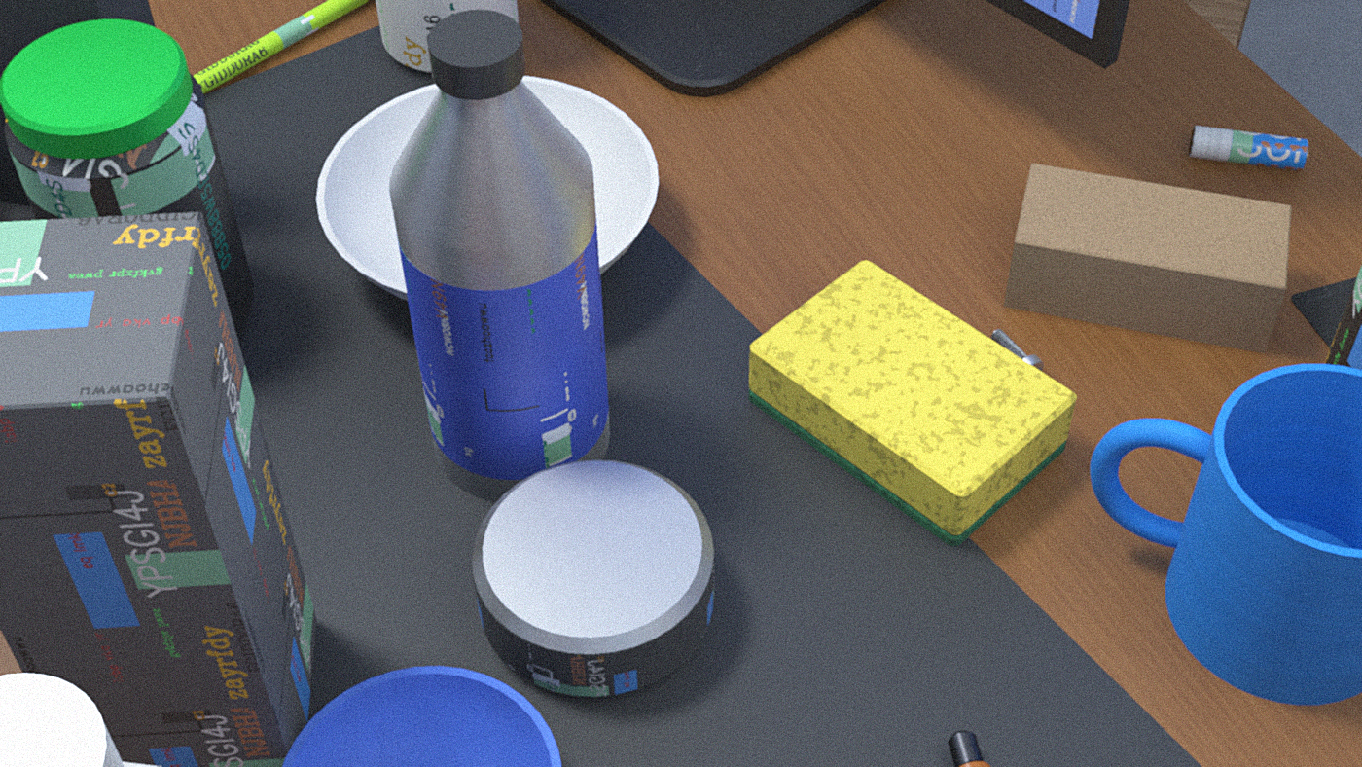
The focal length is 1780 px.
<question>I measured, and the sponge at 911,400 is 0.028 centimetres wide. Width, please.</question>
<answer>0.028 centimetres can't be right. It looks like about 7.5 centimetres.</answer>
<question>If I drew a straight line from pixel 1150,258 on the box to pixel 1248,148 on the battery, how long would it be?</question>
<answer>About 12.2 centimetres</answer>
